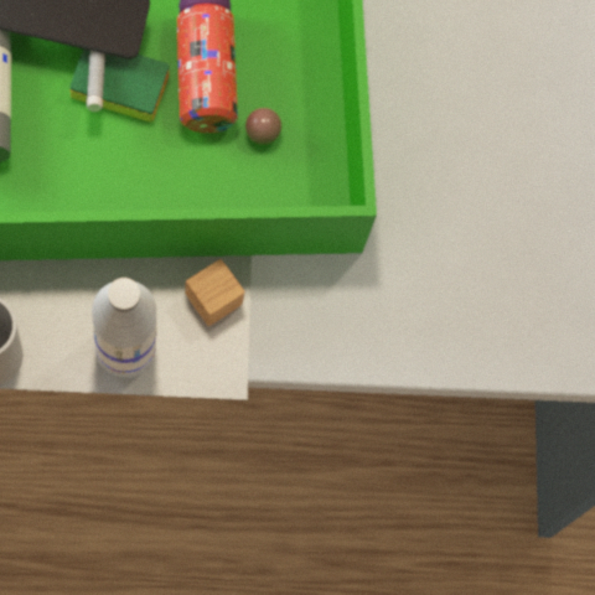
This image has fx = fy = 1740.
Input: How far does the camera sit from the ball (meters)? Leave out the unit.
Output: 1.86
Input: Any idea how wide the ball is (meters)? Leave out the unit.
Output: 0.04
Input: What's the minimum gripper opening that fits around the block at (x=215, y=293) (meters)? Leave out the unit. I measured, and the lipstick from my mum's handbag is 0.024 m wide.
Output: 0.05
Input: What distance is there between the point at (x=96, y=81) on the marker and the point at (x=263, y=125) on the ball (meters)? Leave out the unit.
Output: 0.19
